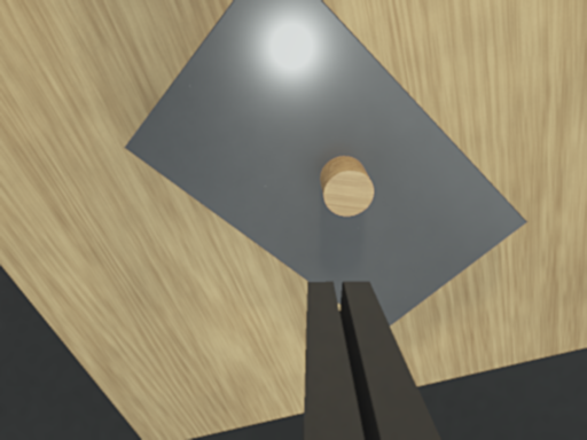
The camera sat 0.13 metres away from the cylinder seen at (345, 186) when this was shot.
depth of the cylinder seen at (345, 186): 0.13 metres
